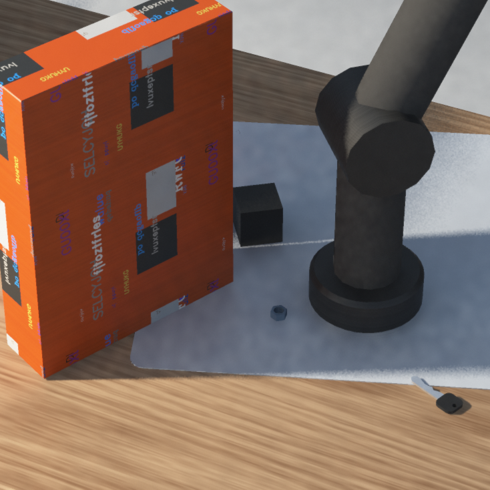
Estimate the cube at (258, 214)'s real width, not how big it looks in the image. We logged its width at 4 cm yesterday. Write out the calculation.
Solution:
True span = 4.0 cm (from the question)
So the width is 4.0 cm.
